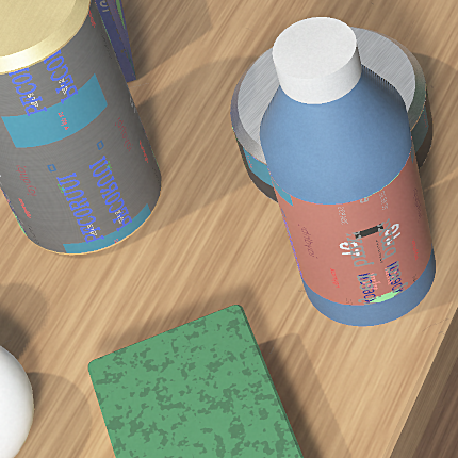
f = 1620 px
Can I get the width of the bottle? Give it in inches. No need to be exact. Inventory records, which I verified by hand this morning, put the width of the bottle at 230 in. I think there's been a mix-up: it looks like 2 in, not 230 in.
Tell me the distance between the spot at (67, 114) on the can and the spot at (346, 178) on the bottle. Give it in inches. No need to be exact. Just about 5 in.
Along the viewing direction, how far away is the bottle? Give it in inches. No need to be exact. Close to 23 in.
